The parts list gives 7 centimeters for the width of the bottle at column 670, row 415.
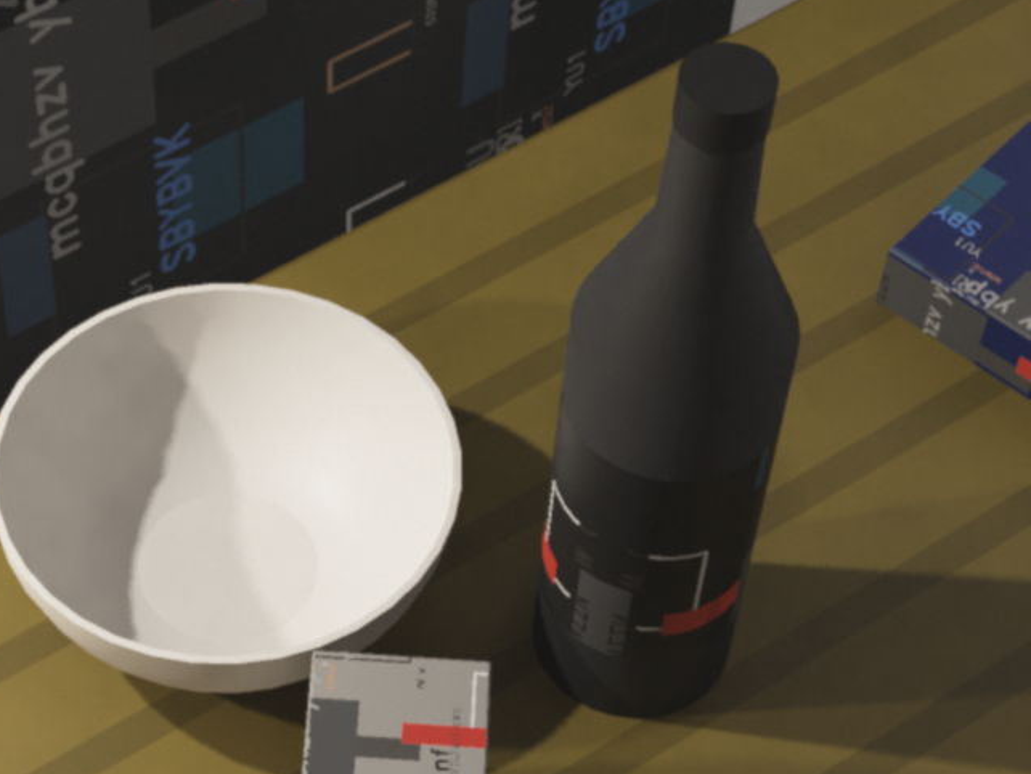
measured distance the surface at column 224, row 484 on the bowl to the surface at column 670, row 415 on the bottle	24 centimeters
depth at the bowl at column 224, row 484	106 centimeters
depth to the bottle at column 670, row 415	86 centimeters
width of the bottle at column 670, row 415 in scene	7 centimeters
